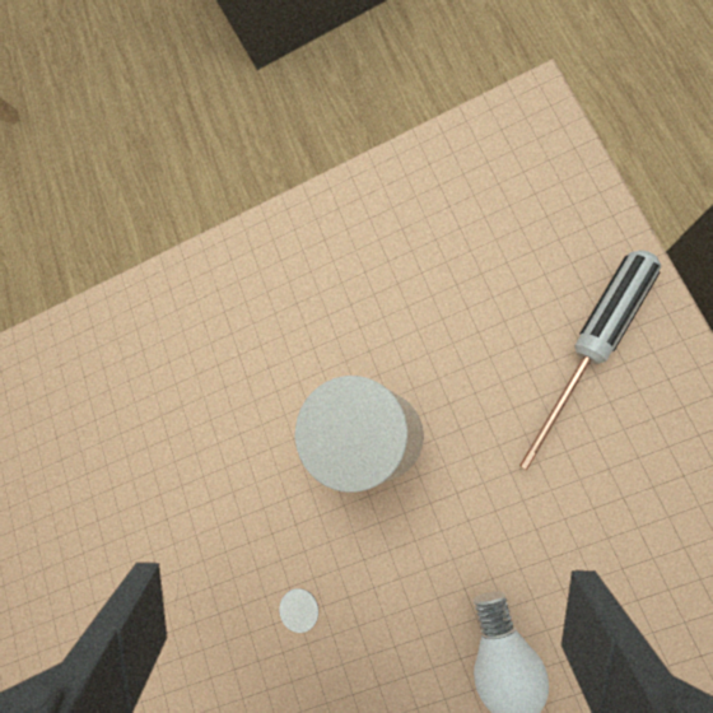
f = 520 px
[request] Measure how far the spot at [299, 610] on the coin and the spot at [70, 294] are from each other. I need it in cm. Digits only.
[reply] 150
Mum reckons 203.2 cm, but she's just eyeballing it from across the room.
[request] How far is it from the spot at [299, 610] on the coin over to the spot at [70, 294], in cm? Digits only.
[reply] 150
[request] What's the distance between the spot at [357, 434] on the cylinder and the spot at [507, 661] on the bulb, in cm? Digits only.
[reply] 12.9
